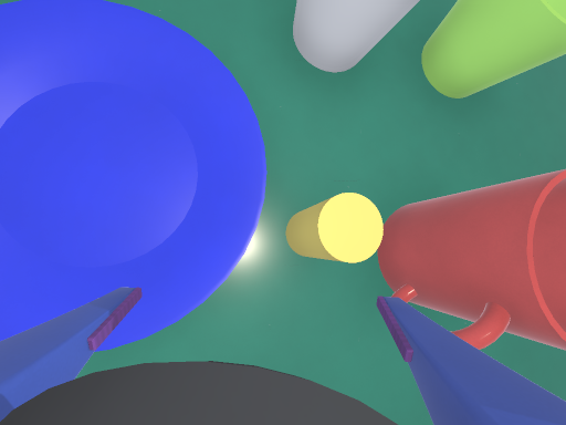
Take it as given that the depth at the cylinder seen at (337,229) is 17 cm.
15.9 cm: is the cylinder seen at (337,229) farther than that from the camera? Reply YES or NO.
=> YES.
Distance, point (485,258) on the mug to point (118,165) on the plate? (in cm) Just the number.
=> 27
